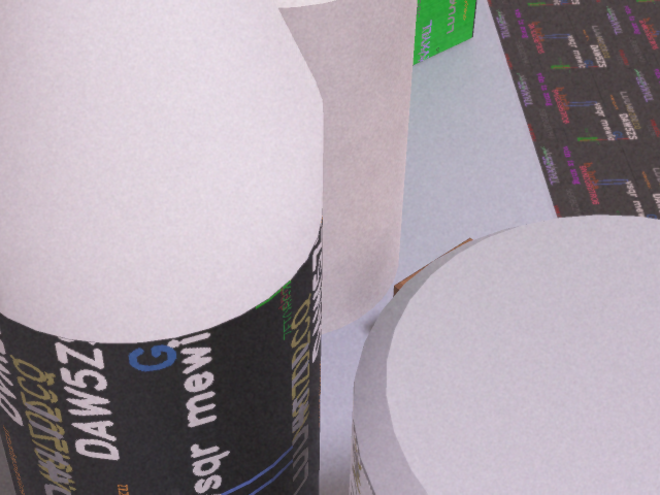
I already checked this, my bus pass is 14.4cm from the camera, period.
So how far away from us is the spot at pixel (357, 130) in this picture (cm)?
27.2

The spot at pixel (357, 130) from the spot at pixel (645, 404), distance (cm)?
13.2

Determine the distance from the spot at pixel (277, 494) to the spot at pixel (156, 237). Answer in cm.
6.6

